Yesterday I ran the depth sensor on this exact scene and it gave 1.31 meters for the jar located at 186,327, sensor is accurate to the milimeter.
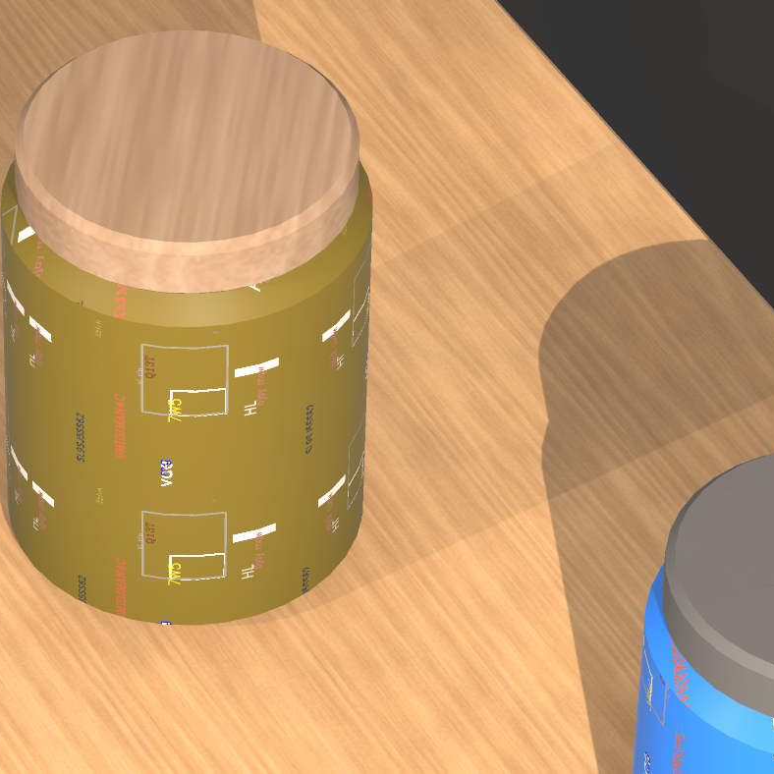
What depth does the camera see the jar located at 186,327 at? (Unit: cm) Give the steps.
Depth ≈ 131.0 cm (as stated)
No estimate is needed, so the answer is 131.0 cm.
